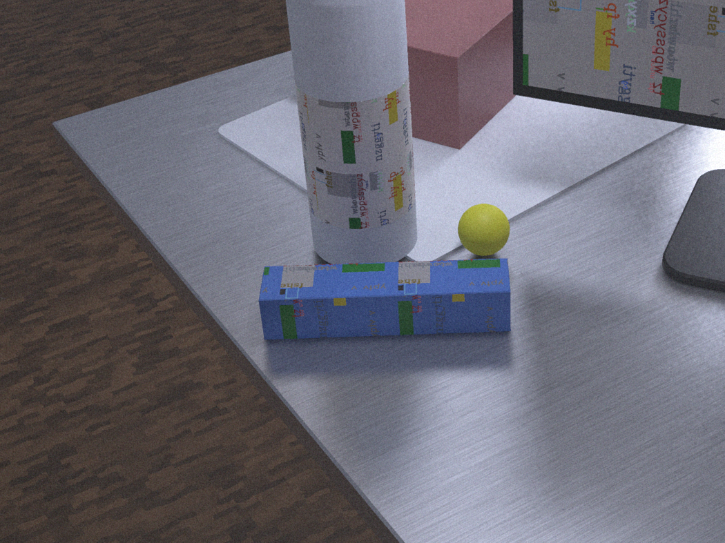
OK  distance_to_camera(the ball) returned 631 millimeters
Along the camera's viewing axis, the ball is 631 millimeters out.
